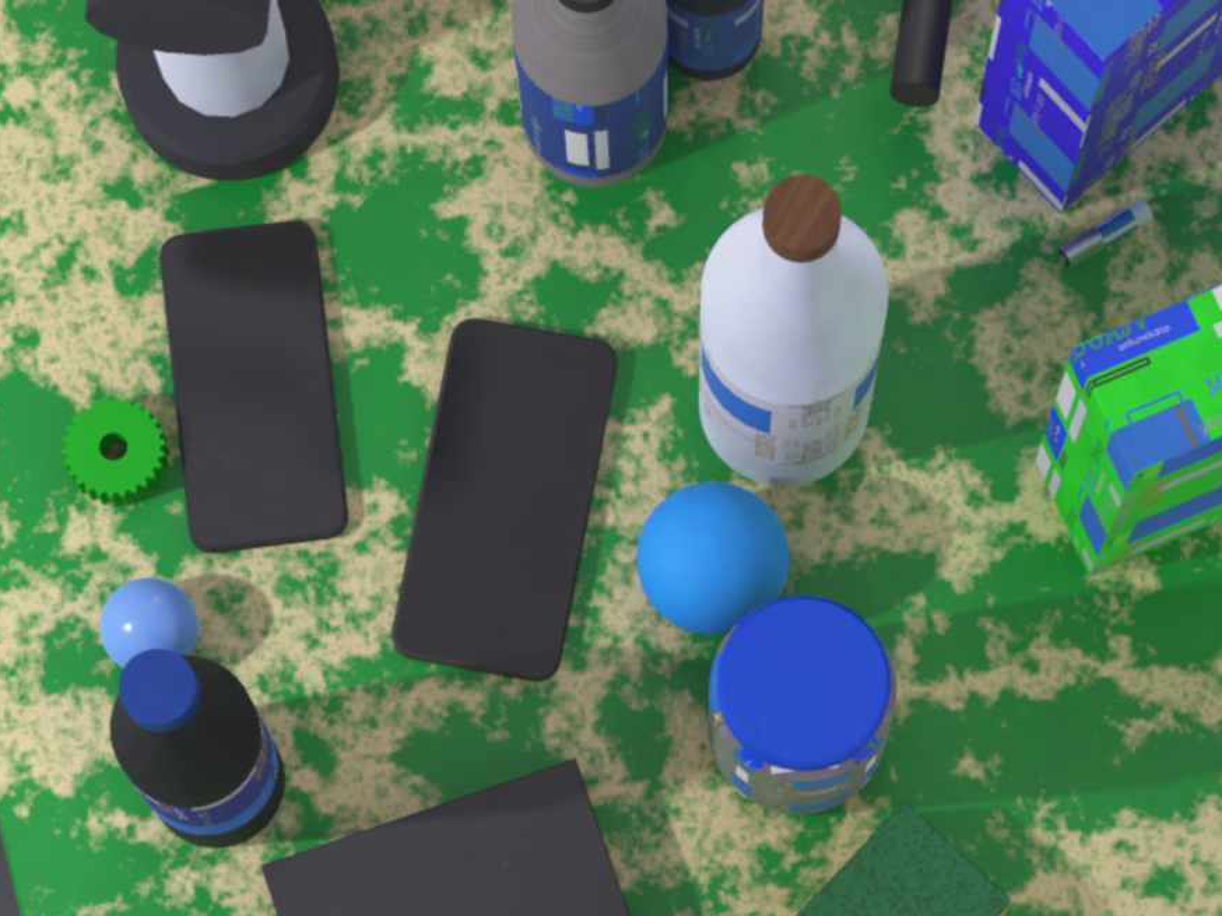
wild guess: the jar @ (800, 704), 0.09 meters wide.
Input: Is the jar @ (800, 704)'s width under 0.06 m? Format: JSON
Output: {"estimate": false}
